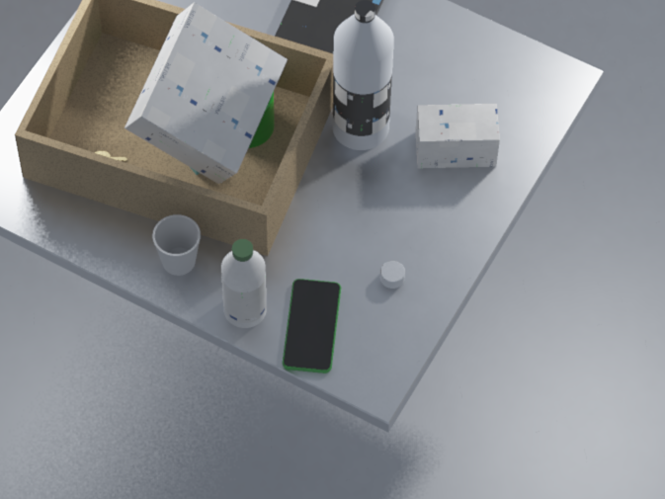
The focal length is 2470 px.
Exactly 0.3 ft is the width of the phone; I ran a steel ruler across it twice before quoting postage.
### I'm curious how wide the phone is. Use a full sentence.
The phone has a width of 0.3 ft.

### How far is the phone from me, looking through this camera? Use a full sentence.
The phone is at a depth of 15.3 ft.

